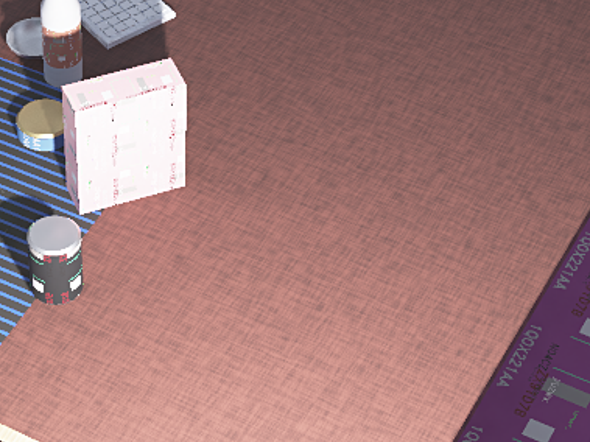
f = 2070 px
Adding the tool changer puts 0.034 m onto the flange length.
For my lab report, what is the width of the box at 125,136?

0.2 m.

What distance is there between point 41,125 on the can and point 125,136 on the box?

0.2 m.

